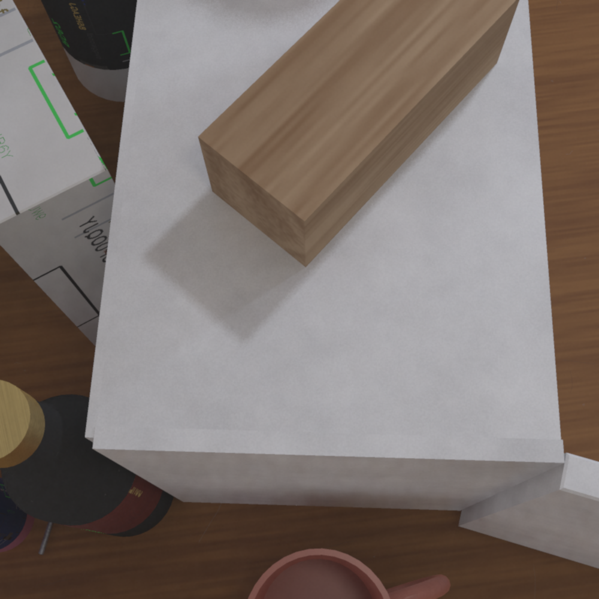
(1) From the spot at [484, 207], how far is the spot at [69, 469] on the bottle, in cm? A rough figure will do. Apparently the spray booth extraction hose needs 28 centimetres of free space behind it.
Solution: Approx. 21 centimetres.
